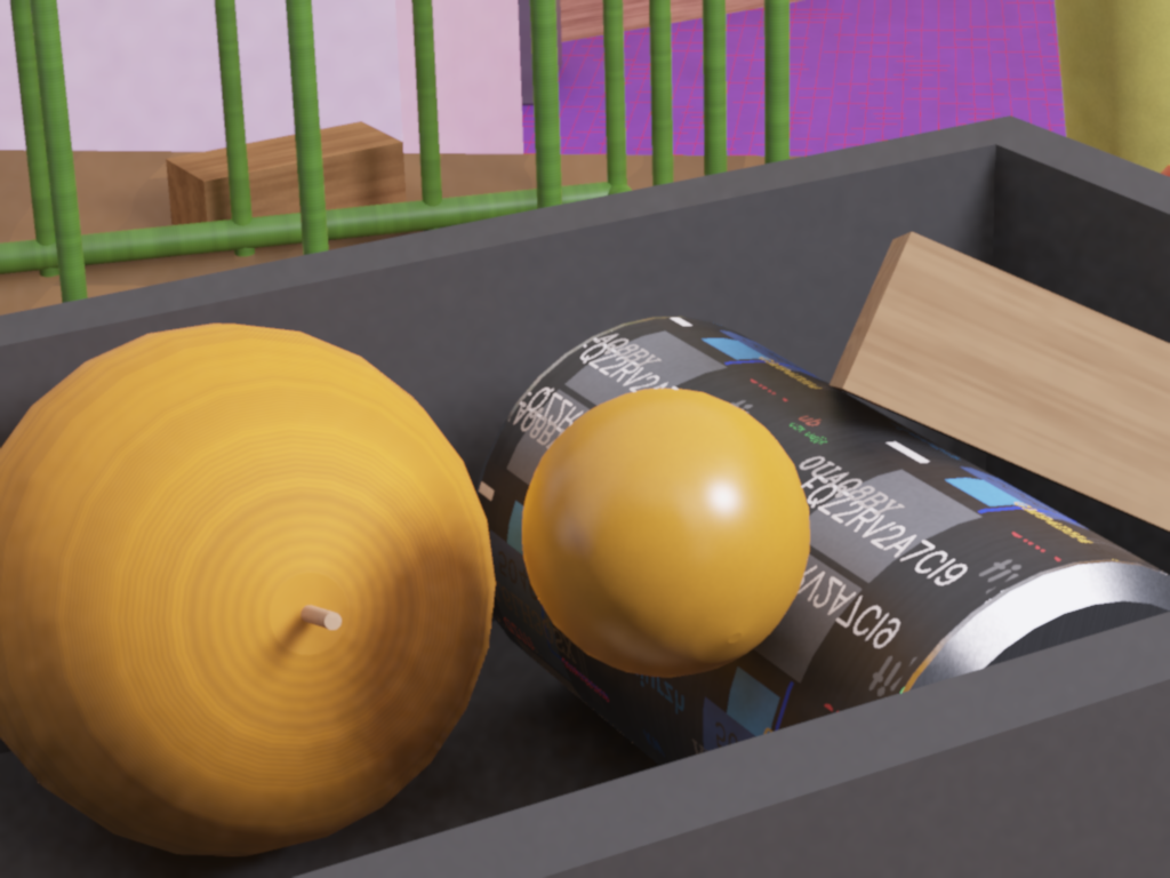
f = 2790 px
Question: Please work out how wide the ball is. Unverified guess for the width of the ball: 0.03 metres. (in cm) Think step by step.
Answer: Depth ≈ 37.9 cm
Endpoints: (522, 533), (809, 533)
Size in the image = 809 - 522 = 287 px
True size = depth × size in the image / focal length = 37.9 × 287 / 2790 = 3.9 cm
